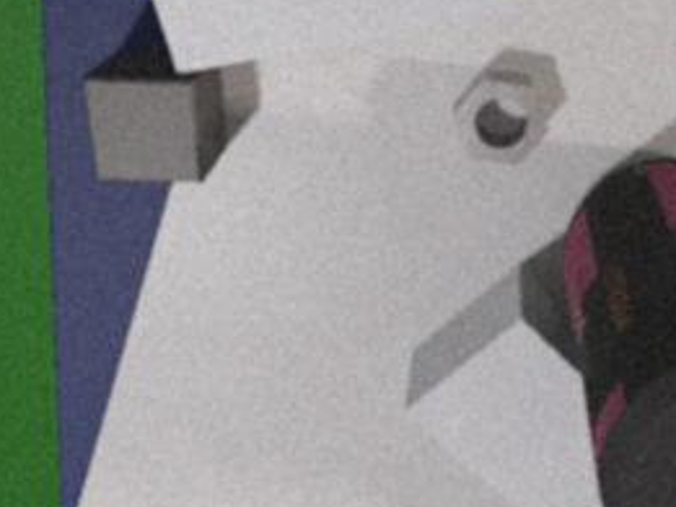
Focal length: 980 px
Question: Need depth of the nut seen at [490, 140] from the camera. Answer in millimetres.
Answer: around 302 mm

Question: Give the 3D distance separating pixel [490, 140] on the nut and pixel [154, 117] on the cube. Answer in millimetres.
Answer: around 100 mm

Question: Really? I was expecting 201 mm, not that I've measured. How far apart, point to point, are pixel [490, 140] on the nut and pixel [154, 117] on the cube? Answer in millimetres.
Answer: around 100 mm

